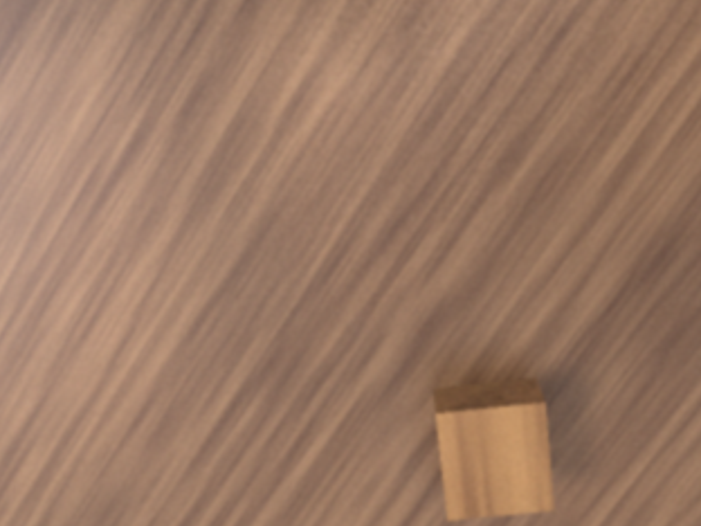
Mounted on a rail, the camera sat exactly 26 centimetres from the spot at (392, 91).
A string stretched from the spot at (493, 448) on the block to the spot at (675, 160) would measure 7.8 centimetres.
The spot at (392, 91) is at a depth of 26 centimetres.
